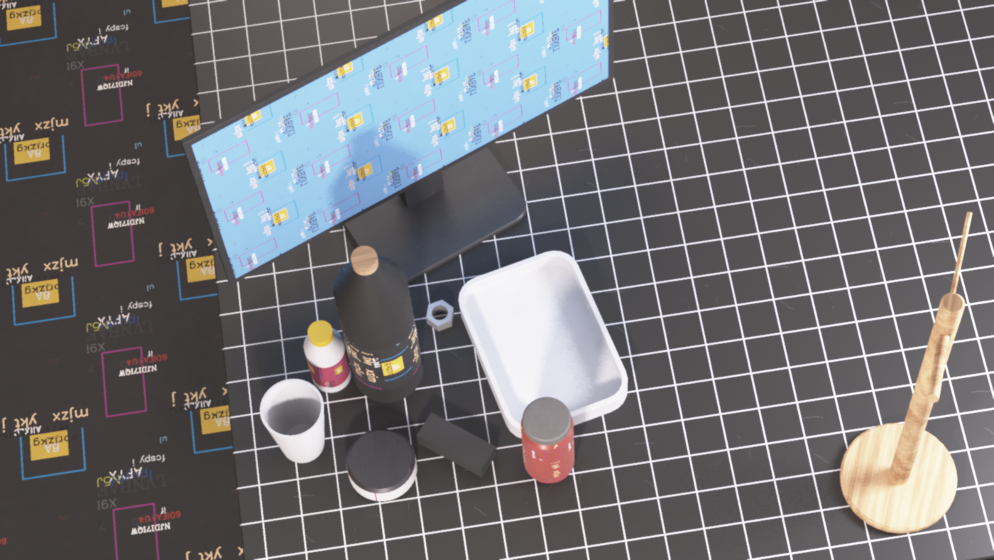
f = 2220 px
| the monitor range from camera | 8.9 ft. |
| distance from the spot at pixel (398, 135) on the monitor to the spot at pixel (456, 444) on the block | 1.3 ft. |
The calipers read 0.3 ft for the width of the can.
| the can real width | 0.3 ft. |
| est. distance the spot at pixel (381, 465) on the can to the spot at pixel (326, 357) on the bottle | 0.5 ft. |
